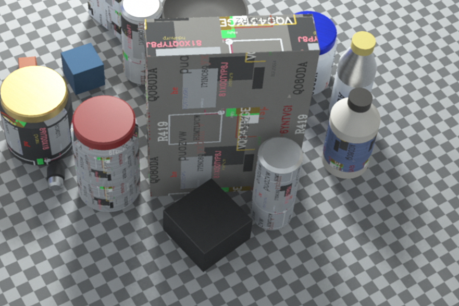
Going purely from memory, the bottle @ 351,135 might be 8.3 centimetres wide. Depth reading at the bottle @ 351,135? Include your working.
Physical span ≈ 6.2 cm
Endpoints: (327, 126), (375, 138)
Span in pixels = √((375 − 327)² + (138 − 126)²) = 49 px
Focal length ≈ 990 px
Depth = focal length × physical span / span in pixels = 990 × 6.2 / 49 = 125.3 cm
